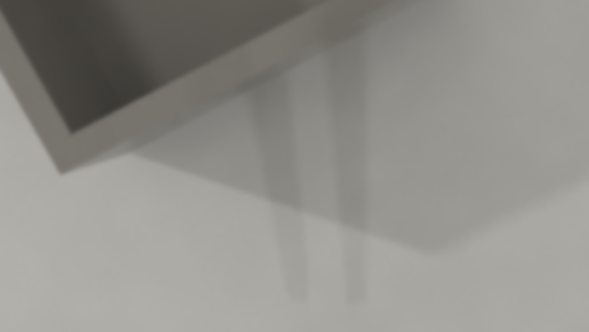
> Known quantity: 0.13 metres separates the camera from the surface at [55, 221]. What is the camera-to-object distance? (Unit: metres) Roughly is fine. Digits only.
0.13
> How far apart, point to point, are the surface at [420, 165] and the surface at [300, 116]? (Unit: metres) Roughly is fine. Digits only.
0.02
